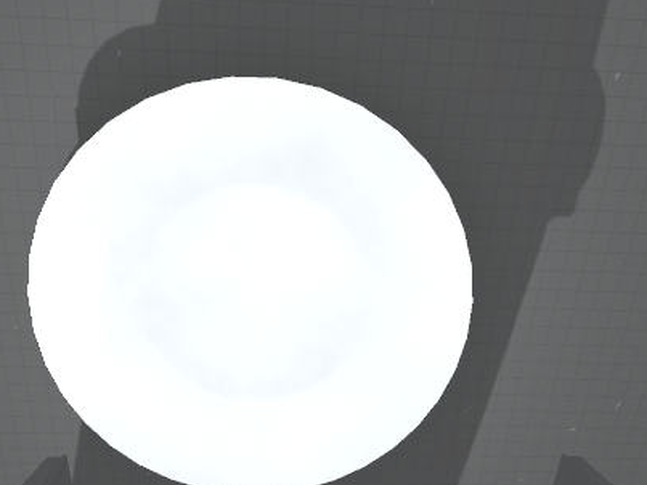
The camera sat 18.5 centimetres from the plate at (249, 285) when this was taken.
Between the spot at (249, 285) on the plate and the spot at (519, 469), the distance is 13.9 centimetres.
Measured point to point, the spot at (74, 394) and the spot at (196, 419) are 4.4 centimetres apart.
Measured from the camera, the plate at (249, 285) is 18.5 centimetres away.
